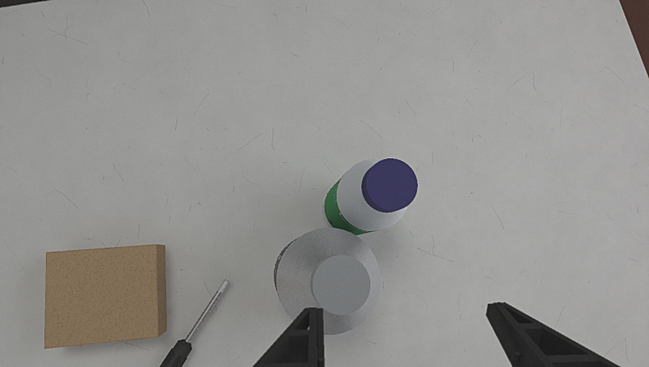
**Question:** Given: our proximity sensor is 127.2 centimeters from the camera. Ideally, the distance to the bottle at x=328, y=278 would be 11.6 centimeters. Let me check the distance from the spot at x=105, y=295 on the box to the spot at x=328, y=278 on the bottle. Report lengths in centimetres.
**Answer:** 18.2 centimeters.

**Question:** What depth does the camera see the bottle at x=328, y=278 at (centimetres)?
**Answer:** 22.2 centimeters.

